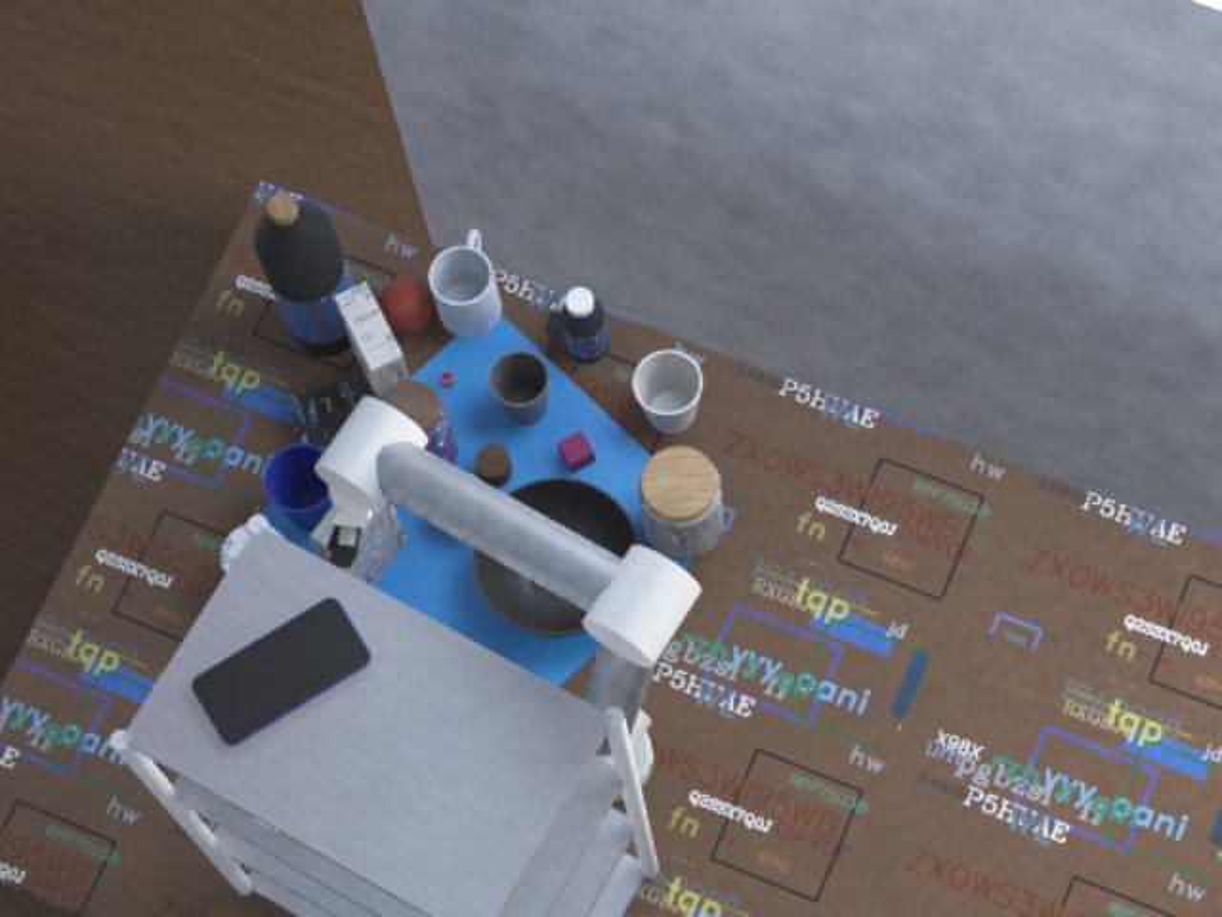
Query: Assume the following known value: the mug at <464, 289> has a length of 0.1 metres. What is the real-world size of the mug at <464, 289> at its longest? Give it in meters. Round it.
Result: 0.1 metres
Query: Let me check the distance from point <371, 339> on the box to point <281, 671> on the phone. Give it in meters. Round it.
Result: ~0.6 metres
